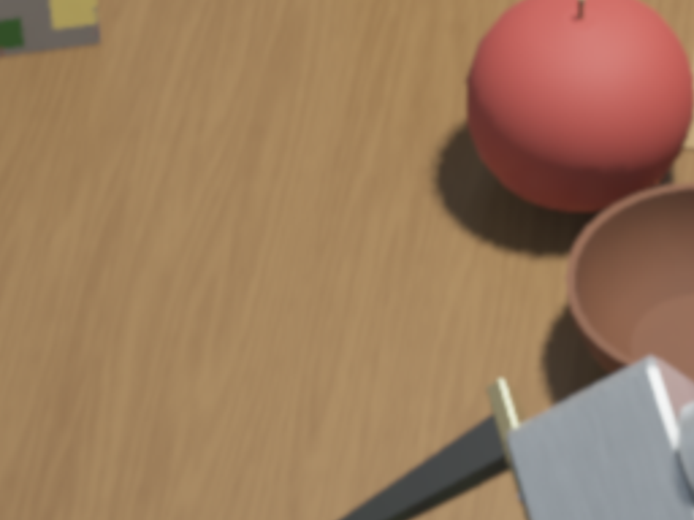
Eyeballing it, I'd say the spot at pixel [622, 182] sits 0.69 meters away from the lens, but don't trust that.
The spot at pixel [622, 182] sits 1.43 meters from the camera.
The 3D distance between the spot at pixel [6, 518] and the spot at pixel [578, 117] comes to 0.25 meters.
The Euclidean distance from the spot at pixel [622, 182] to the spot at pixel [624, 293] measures 0.04 meters.
